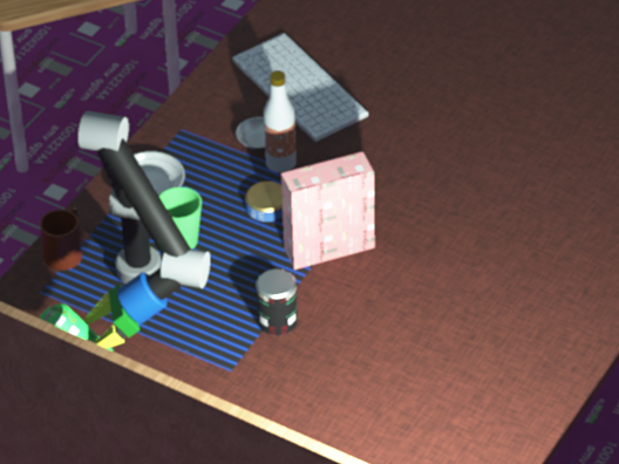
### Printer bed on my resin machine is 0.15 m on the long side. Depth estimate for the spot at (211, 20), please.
6.66 m

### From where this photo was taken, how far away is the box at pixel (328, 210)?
5.09 m

